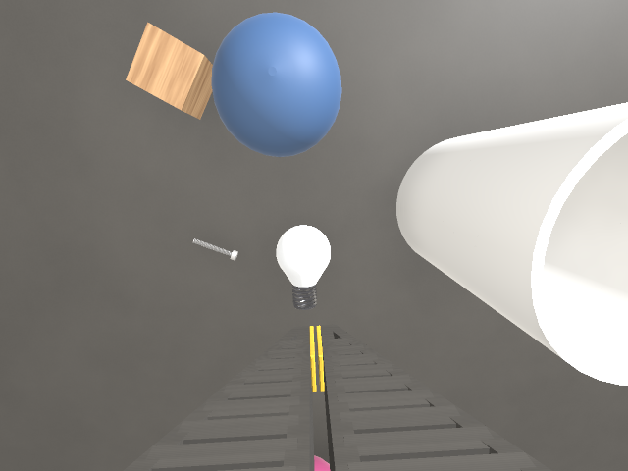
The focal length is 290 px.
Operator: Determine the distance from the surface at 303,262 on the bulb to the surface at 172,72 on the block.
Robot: about 0.11m
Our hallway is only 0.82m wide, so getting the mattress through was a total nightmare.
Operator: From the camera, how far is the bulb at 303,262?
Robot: about 0.15m
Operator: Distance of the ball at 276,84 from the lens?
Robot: about 0.11m
